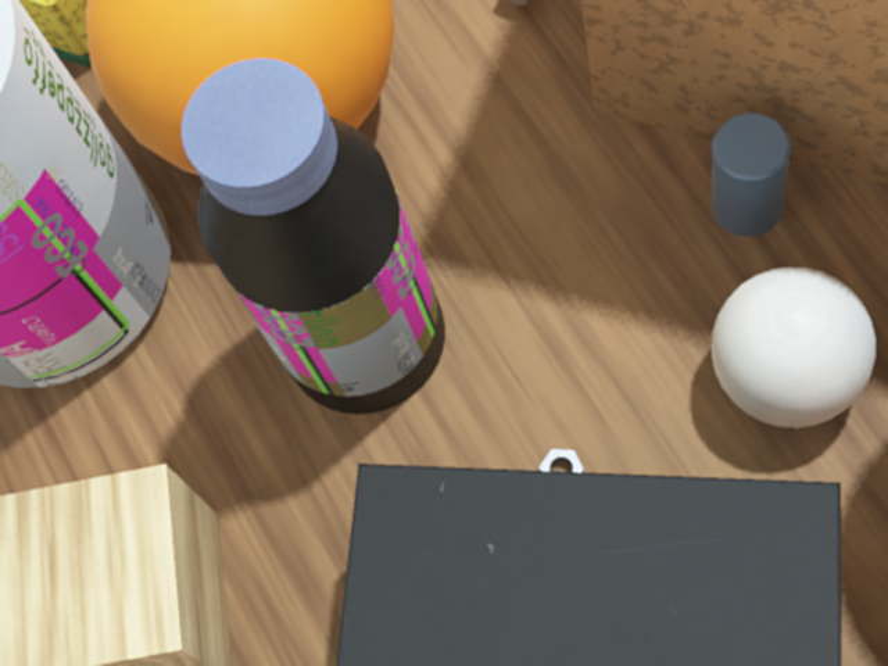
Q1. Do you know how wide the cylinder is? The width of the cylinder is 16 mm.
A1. 16 mm

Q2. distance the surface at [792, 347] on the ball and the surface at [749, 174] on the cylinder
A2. around 43 mm

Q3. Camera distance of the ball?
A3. around 327 mm

